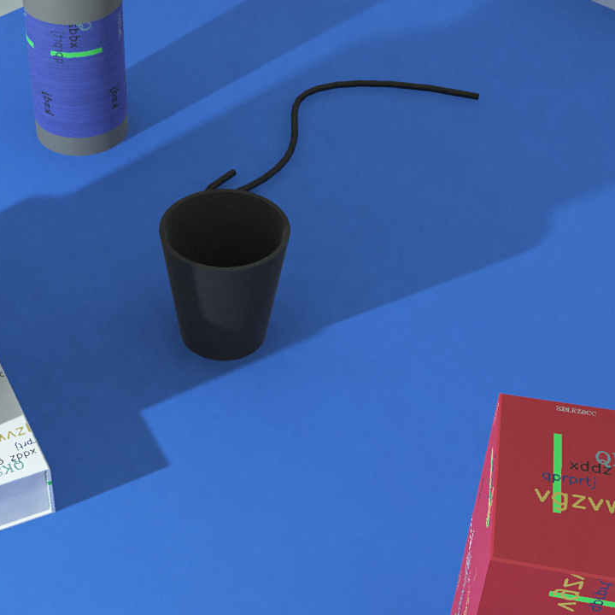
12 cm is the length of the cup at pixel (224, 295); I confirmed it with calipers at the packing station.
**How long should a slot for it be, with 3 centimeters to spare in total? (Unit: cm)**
15 centimeters

